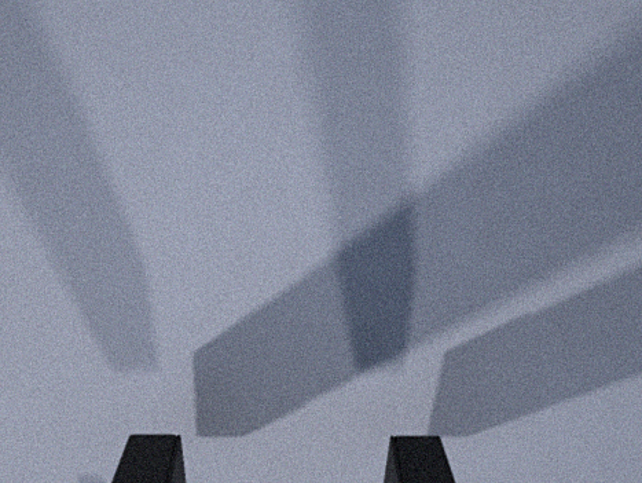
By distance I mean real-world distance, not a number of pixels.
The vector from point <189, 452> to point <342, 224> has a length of 2.6 inches.
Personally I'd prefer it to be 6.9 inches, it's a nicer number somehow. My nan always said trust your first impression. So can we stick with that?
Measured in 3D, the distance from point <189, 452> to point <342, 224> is 2.6 inches.
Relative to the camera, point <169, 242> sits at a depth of 4.4 inches.
